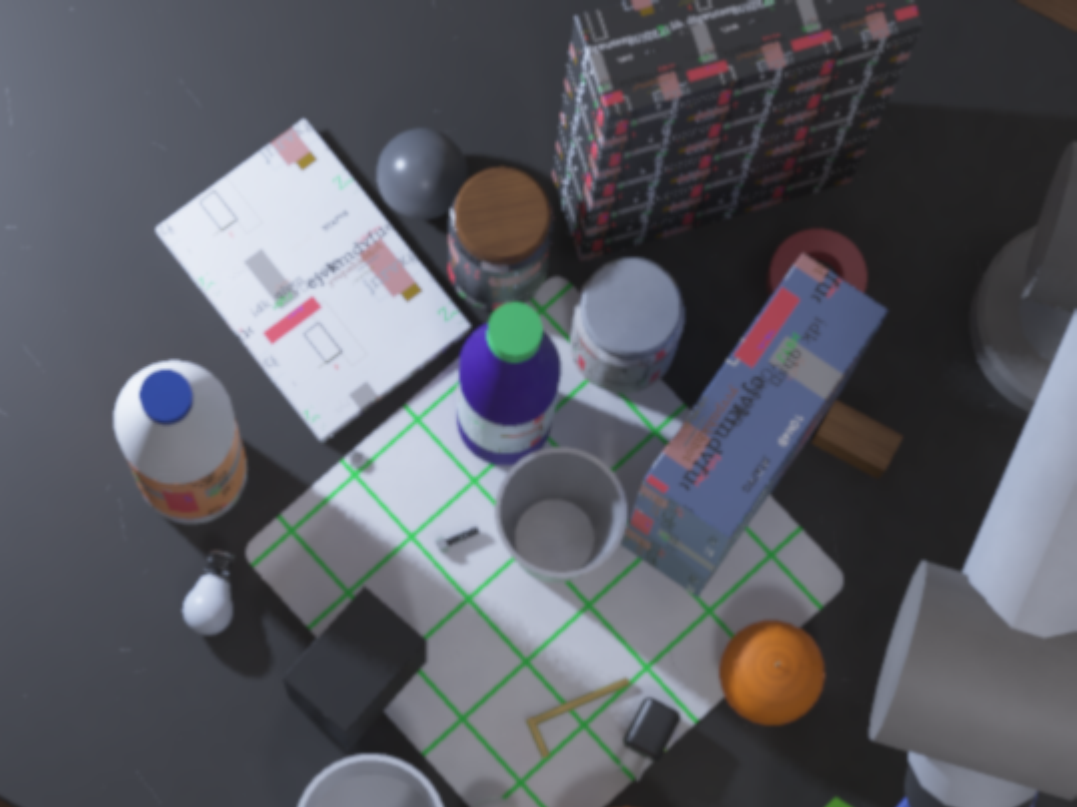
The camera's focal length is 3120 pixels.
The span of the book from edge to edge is 0.4 ft.
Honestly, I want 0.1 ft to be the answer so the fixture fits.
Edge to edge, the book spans 0.4 ft.
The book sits 6.4 ft from the camera.
